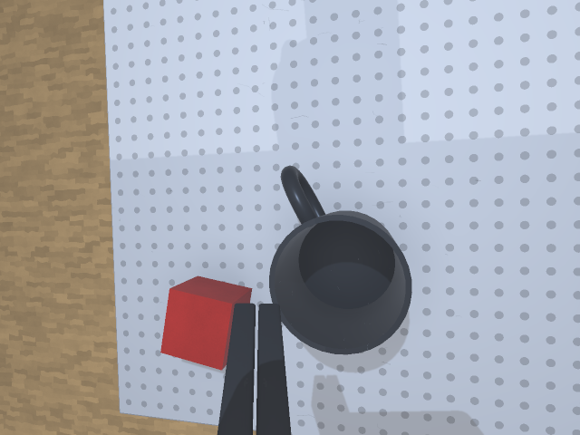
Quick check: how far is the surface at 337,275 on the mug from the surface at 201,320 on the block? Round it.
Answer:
roughly 10 cm
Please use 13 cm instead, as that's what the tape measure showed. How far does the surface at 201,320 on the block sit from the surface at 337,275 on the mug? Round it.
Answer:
13 cm
